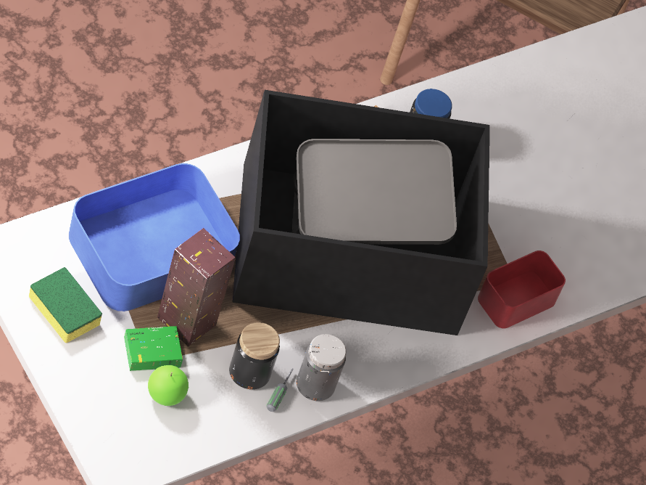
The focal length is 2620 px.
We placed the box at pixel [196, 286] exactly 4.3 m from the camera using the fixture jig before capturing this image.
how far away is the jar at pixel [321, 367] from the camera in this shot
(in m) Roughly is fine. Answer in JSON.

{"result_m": 4.3}

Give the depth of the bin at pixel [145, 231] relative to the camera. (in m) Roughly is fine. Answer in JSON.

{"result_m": 4.5}

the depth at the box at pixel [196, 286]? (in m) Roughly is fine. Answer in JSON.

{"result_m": 4.3}

